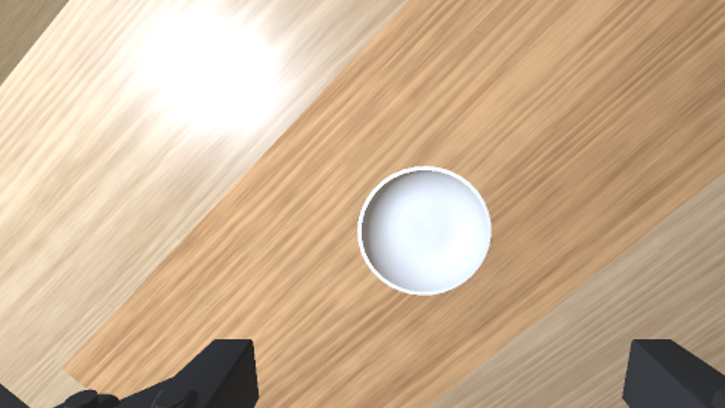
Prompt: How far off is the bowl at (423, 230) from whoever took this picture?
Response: 33.4 cm.

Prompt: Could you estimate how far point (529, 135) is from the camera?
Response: 31.4 cm.

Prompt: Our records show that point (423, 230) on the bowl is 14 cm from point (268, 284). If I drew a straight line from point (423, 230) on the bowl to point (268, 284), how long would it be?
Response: 14 cm.

